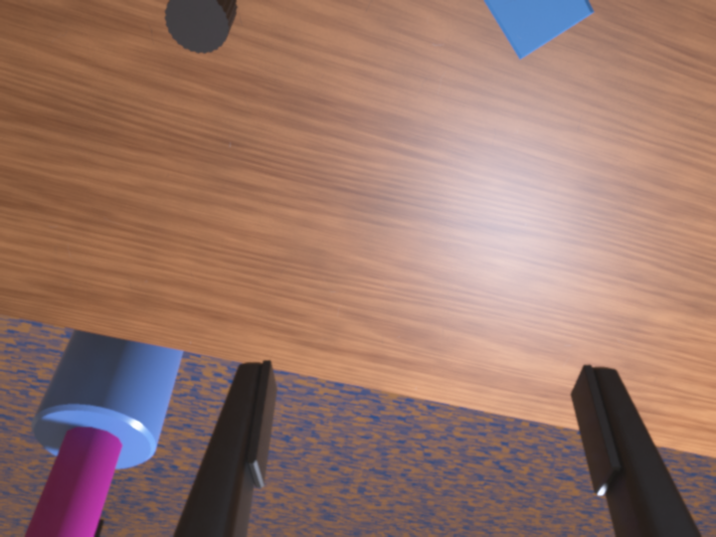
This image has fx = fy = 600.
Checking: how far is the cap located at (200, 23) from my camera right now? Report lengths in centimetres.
23.2
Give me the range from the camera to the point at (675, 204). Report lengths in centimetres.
31.4
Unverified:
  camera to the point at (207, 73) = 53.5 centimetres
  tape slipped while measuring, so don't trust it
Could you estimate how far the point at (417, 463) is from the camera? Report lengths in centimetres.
206.8
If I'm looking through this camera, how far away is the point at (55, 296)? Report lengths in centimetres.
37.1
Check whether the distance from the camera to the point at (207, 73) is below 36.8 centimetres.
yes
